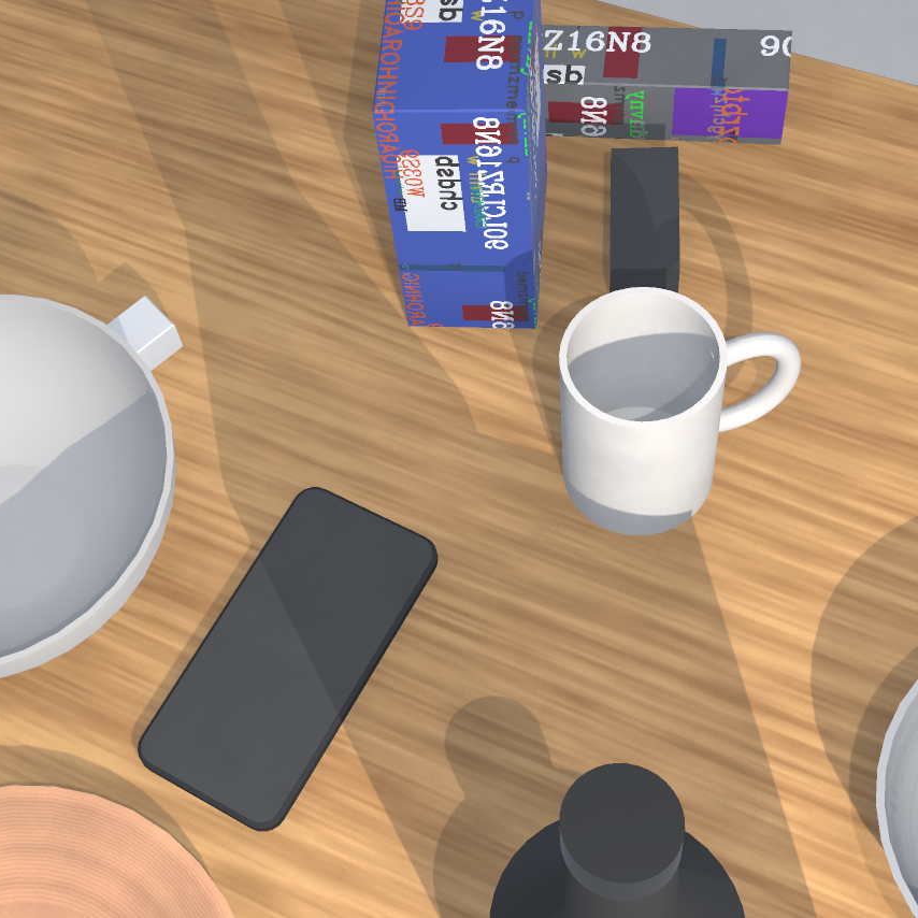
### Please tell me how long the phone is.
15.2 cm

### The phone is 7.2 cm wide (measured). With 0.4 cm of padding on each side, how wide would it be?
8 cm

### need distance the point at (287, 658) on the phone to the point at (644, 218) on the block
26.2 cm

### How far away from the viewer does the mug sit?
78.3 cm

